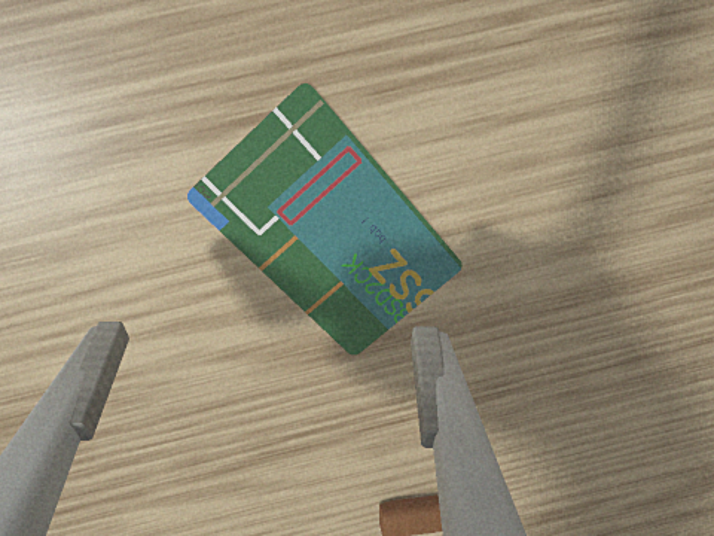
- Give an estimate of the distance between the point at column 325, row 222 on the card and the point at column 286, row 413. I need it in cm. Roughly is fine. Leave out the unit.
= 8
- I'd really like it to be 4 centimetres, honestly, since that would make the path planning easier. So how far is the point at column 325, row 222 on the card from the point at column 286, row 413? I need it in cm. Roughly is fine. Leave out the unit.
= 8
